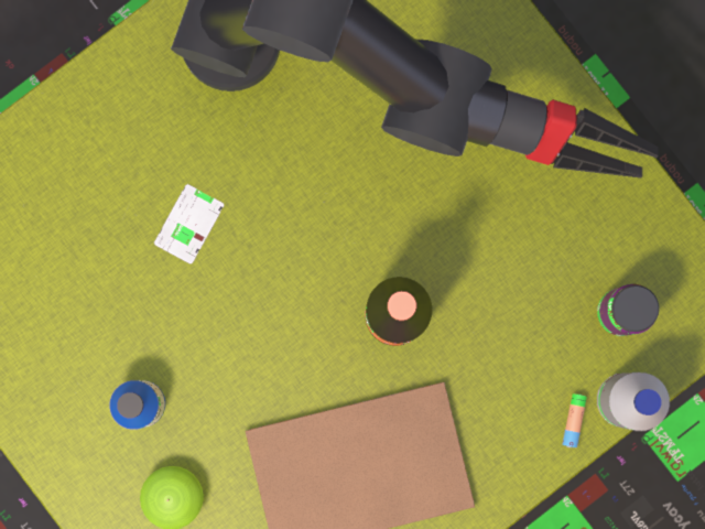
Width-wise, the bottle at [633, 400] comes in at 7 centimetres.
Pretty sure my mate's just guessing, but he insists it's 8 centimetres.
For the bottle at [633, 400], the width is 7 centimetres.
